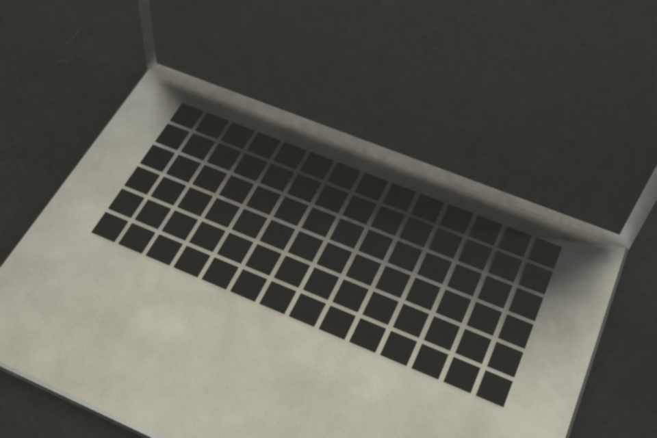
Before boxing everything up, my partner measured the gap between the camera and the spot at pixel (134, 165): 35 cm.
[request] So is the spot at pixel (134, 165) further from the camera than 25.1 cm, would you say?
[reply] yes
